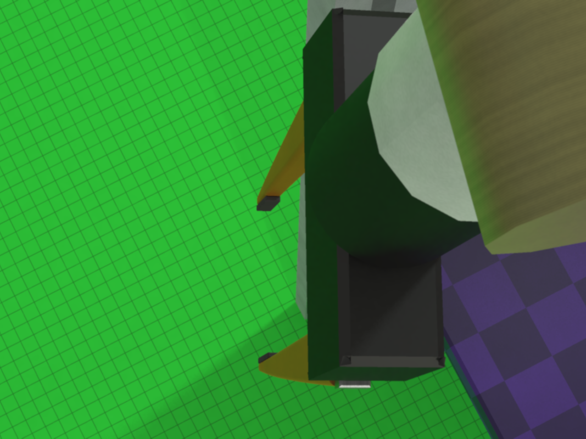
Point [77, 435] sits 1534 millimetres from the camera.
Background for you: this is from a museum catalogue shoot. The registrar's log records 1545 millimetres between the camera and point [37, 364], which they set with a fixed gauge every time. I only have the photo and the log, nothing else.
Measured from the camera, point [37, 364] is 1545 millimetres away.
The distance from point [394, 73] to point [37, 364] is 1268 millimetres.
